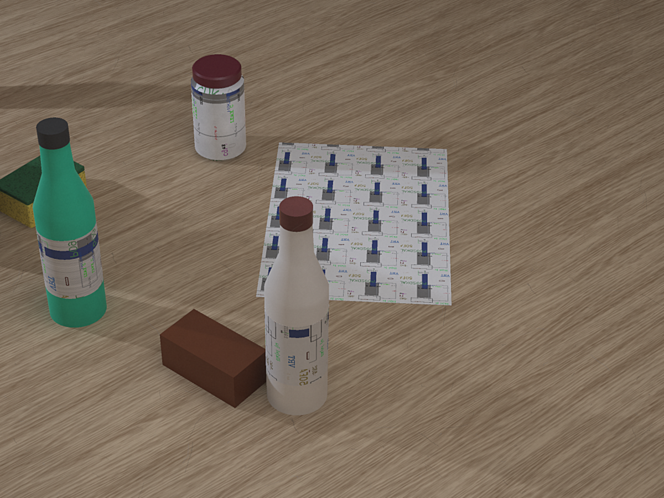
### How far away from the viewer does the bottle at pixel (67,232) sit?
~50.6 in

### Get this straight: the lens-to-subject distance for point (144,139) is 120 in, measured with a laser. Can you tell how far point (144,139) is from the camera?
120 in

